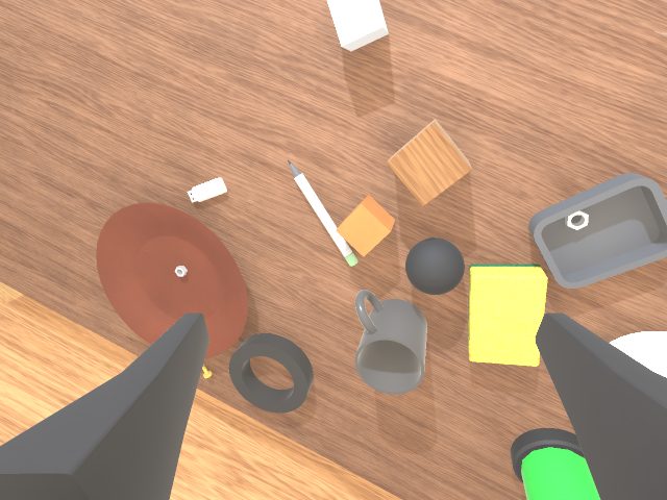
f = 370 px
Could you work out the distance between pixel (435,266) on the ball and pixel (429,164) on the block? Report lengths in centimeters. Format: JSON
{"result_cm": 9.2}
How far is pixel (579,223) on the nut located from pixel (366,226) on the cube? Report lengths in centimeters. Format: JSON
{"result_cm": 19.4}
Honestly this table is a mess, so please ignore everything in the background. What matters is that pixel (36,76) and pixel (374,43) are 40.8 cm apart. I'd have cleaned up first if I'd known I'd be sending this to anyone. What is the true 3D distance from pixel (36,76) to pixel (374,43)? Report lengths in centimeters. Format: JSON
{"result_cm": 40.8}
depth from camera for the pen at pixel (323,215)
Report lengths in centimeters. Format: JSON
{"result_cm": 39.4}
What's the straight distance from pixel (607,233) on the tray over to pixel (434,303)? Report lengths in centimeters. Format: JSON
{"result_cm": 17.4}
